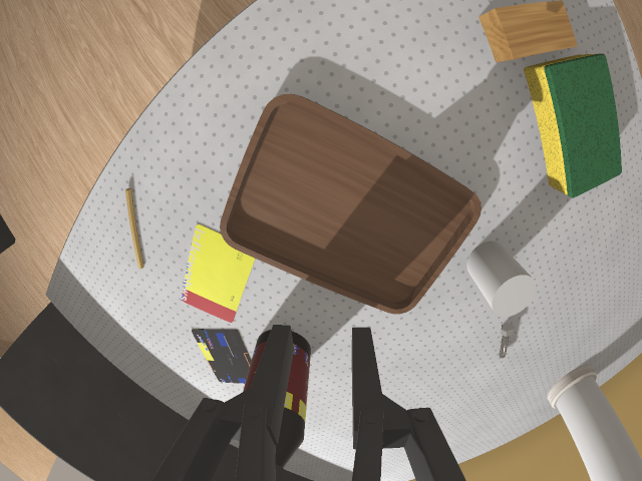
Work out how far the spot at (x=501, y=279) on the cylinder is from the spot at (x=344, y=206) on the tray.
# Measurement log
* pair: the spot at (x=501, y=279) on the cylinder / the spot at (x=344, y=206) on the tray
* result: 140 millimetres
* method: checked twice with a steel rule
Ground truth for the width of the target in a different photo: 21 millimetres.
You said it's 140 millimetres.
